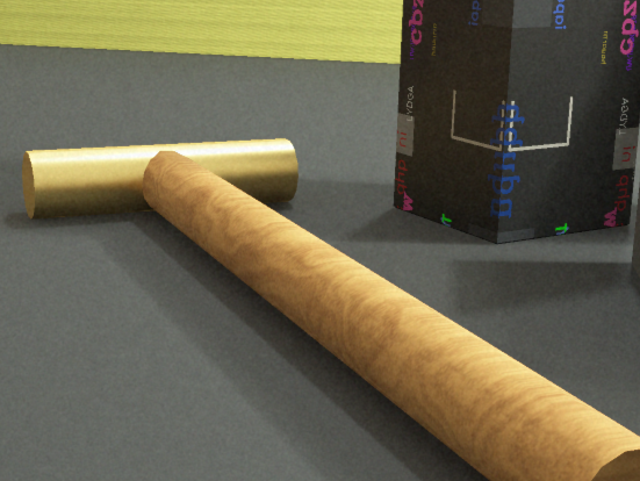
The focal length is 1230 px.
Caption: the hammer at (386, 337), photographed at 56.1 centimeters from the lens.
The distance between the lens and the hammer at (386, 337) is 56.1 centimeters.
